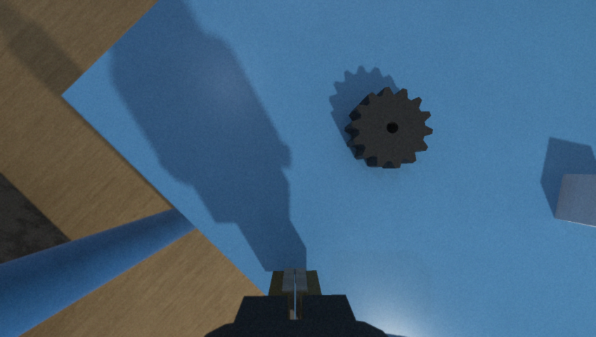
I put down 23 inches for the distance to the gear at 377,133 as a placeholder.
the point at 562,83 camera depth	6.4 inches
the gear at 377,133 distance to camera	5.5 inches
